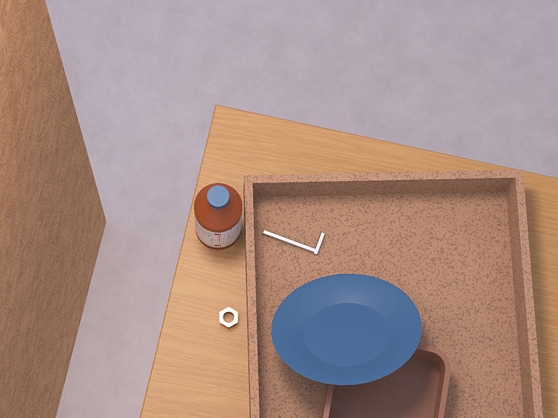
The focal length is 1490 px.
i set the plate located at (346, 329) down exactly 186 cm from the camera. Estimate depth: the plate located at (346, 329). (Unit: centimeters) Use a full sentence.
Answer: The camera is separated from the plate located at (346, 329) by 186 cm.
